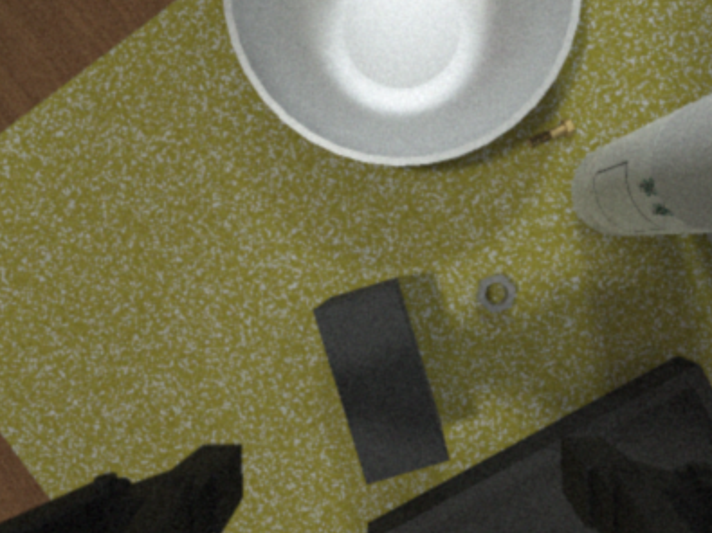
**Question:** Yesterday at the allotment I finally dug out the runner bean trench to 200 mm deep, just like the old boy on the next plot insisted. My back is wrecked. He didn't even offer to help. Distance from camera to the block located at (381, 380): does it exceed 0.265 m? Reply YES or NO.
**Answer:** NO.

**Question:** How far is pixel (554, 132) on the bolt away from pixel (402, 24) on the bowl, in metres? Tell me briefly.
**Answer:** 0.087 m

